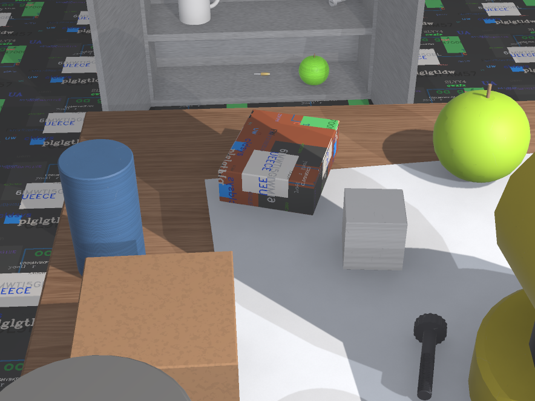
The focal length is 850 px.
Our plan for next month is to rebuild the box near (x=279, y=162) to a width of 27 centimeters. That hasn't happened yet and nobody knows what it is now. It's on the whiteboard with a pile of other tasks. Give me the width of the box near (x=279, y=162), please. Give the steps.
Depth ≈ 62.1 cm
Edges: (228, 152), (330, 168)
Size in pixels = sqrt((330 - 228)^2 + (168 - 152)^2) = 103 px
True size = depth * size in pixels / focal length = 62.1 * 103 / 850 = 7.5 cm
